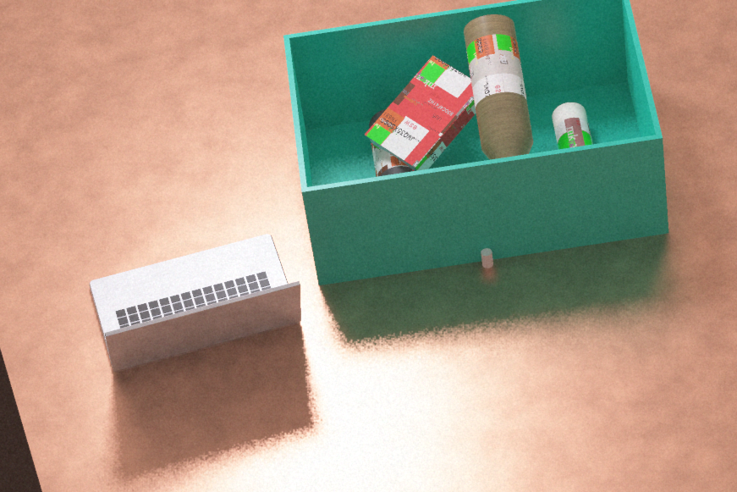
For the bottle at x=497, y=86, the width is 0.09m.
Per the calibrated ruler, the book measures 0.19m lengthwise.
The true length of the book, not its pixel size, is 0.19m.
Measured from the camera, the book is 5.44m away.
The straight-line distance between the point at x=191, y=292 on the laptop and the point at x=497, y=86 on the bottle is 0.64m.
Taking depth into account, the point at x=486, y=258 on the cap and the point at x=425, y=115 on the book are 0.29m apart.
